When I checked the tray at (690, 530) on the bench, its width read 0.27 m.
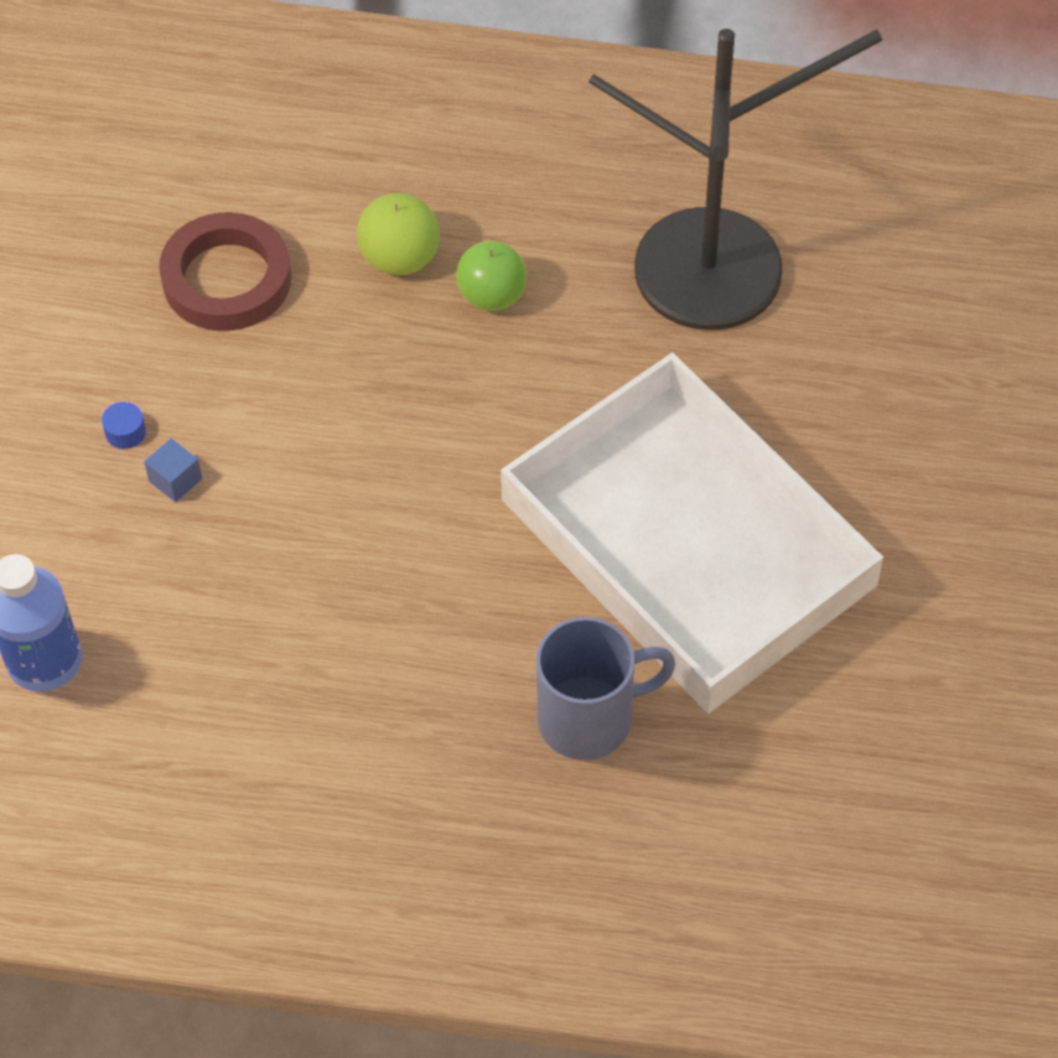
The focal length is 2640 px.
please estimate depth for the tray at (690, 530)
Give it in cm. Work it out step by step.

Actual size = 27.0 cm (from the question)
Edges: (582, 414), (802, 642)
Size in pixels = sqrt((802 - 582)^2 + (642 - 414)^2) = 317 px
Distance = focal length * actual size / size in pixels = 2640 * 27.0 / 317 = 224.9 cm
